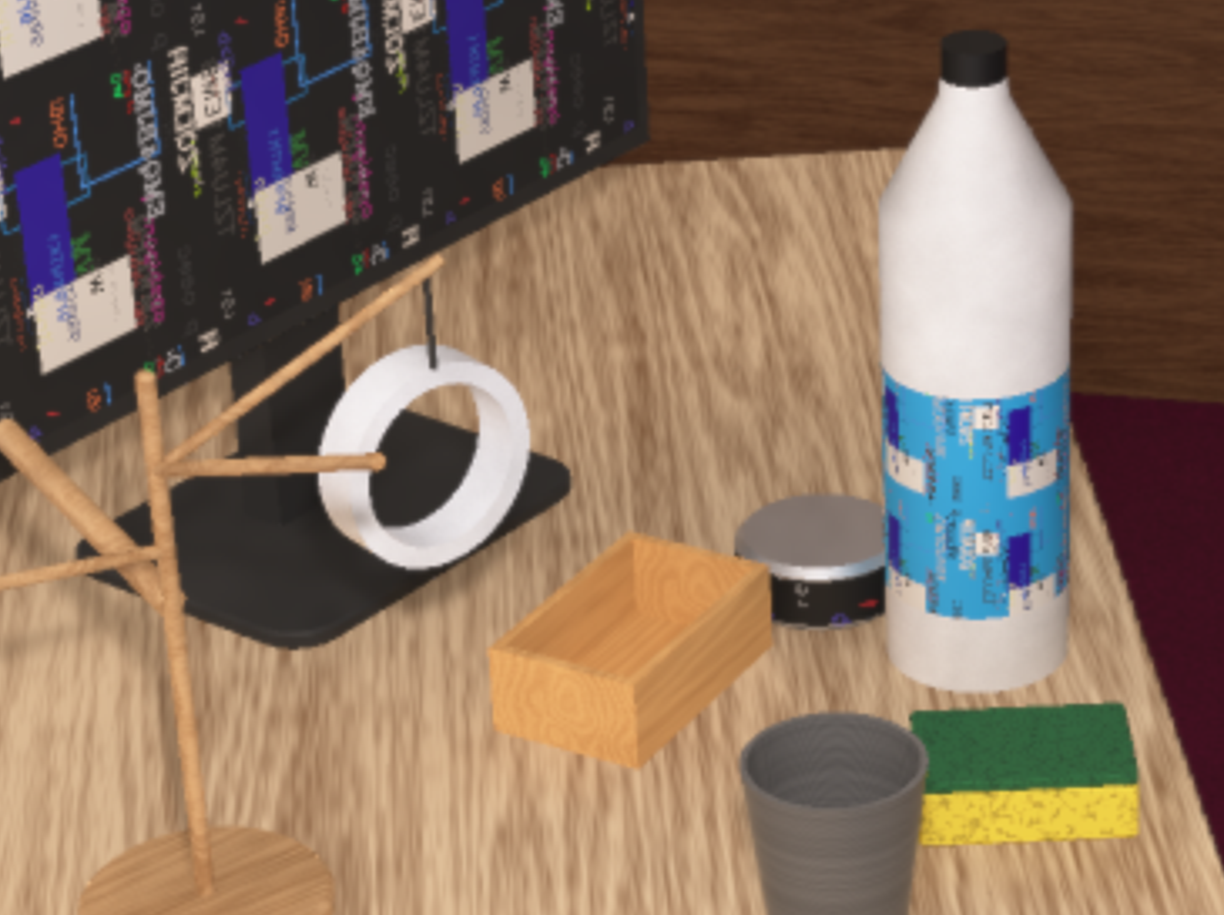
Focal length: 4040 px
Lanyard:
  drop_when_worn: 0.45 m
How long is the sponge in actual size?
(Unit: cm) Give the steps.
Depth: about 178.4 cm
Opposite edges: (926, 778), (1133, 769)
Size in the image = sqrt((1133 - 926)^2 + (778 - 769)^2) = 207 px
Actual size = depth * size in the image / focal length = 178.4 * 207 / 4040 = 9.1 cm
